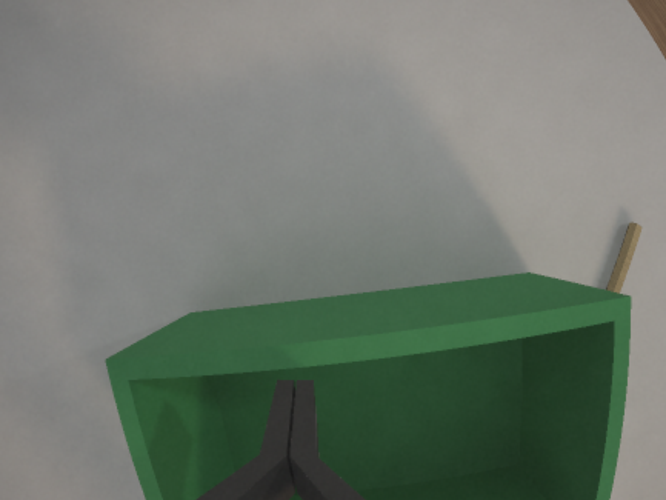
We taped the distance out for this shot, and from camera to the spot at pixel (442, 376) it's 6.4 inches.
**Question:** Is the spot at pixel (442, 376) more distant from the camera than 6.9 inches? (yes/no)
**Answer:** no

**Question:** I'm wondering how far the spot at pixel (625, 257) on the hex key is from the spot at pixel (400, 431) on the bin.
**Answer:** Straight line: 5 inches.

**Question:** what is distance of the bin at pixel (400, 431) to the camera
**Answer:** The depth is 6.4 inches.

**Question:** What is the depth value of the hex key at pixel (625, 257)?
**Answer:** The depth is 6.1 inches.

